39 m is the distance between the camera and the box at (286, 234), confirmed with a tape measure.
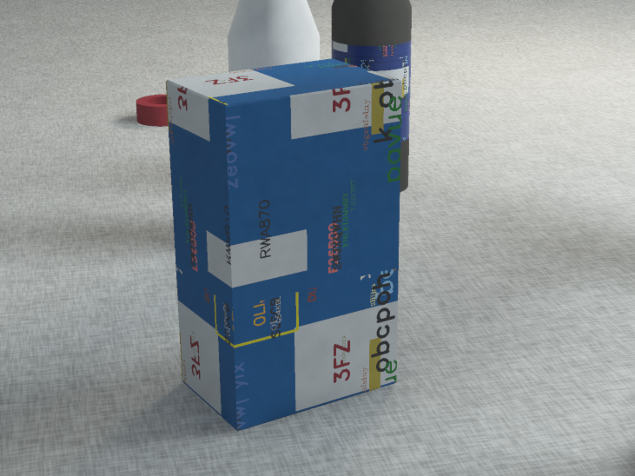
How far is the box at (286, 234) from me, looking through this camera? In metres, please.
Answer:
Roughly 0.526 m. The 39 m figure must have the wrong number or unit.
